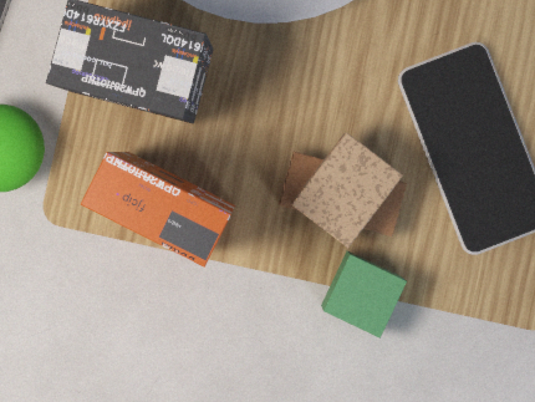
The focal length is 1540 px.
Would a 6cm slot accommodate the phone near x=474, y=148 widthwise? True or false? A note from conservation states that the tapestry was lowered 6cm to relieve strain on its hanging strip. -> False
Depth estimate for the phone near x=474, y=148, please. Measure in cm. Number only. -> 118
